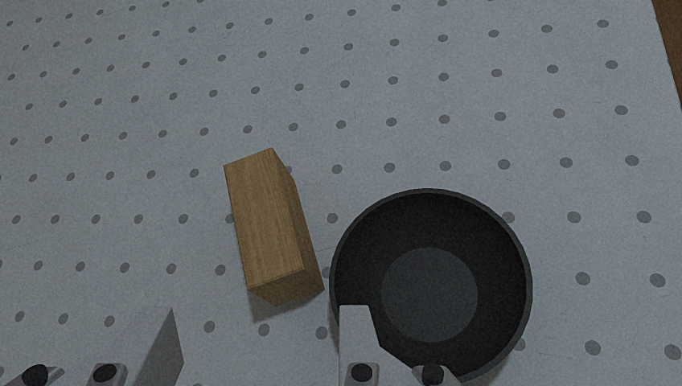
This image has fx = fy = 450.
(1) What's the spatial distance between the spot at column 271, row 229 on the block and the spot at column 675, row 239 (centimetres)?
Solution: 22.6
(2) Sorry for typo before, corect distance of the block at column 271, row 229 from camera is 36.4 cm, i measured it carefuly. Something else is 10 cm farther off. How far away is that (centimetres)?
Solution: 46.4
